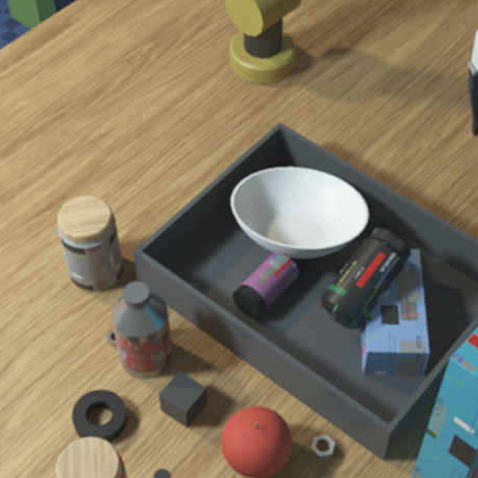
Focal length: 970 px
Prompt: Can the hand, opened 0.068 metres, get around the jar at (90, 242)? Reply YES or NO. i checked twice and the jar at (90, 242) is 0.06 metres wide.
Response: YES

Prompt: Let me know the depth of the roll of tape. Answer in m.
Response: 0.995

